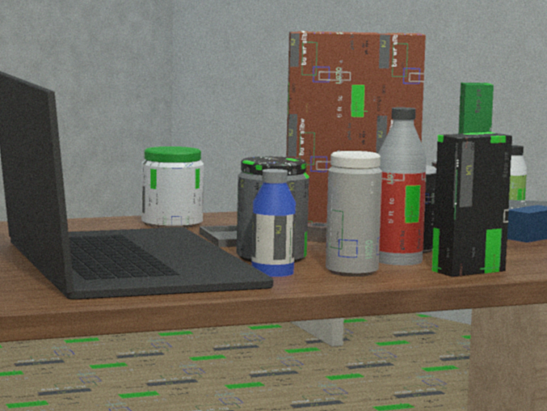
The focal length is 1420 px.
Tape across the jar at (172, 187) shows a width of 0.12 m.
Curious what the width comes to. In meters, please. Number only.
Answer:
0.12
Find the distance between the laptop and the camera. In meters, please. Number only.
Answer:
2.44
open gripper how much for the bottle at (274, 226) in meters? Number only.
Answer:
0.07
